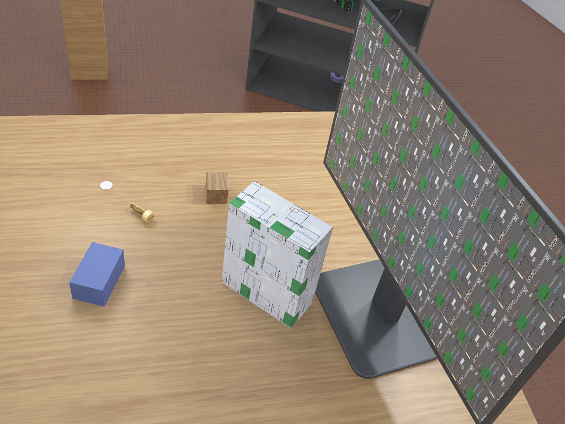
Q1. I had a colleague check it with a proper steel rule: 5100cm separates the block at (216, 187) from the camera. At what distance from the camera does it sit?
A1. Roughly 124.1cm. The 5100cm figure must have the wrong number or unit.

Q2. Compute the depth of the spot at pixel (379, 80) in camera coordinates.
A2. approx. 95.9cm

